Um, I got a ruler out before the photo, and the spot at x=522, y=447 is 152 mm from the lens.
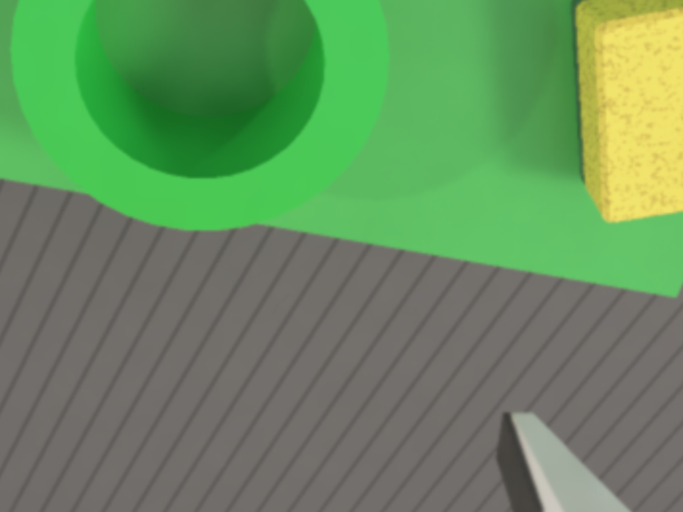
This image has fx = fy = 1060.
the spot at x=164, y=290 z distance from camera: 372 mm
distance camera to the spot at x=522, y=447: 152 mm
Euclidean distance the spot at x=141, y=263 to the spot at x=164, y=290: 14 mm
